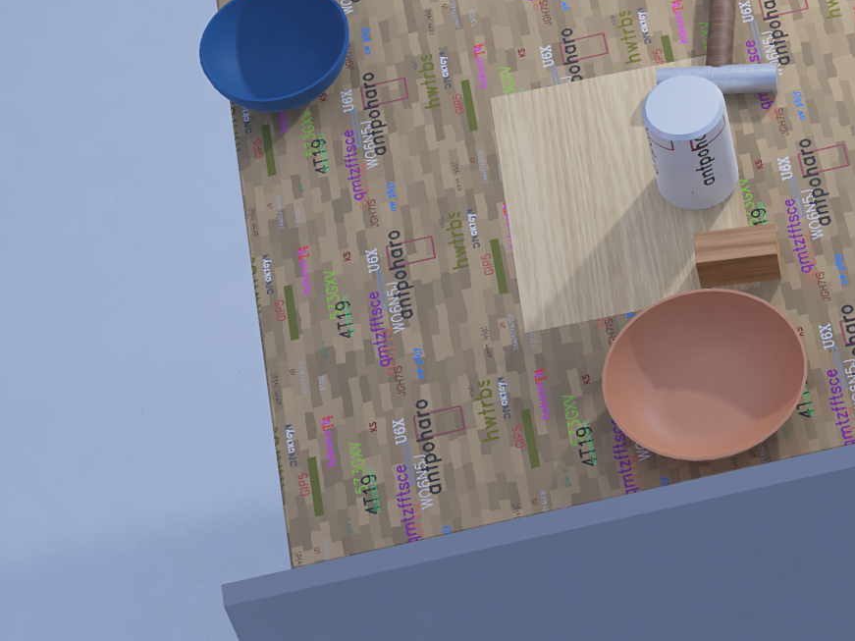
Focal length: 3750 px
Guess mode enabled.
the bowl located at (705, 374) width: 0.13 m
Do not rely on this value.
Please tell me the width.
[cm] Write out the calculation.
Distance ≈ 322.3 cm
Endpoints: (603, 374), (806, 374)
Size in the image = 806 − 603 = 203 px
True size = distance × size in the image / focal length = 322.3 × 203 / 3750 = 17.4 cm
